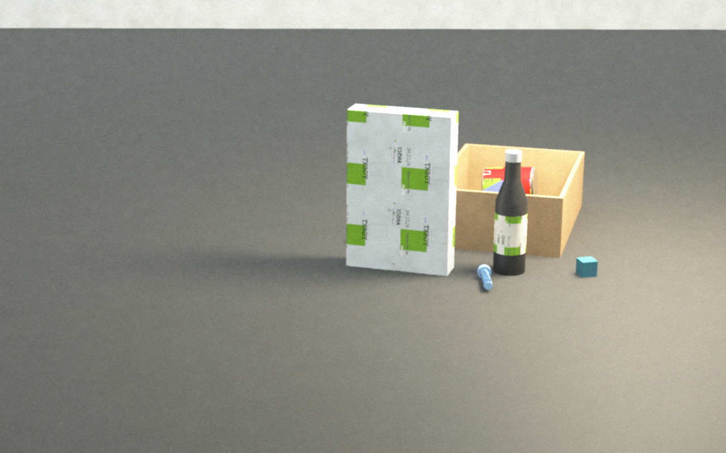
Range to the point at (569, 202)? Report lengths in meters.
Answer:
Its depth is about 2.87 m.
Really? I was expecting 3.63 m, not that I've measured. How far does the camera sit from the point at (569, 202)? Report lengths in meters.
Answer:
Looks like 2.87 m.
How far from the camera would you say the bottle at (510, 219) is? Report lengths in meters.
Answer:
Around 2.65 m.
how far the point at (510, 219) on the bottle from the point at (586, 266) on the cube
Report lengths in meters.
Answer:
About 0.17 m apart.
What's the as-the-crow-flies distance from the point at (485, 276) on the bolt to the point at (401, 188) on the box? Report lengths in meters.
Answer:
It's about 0.22 m.
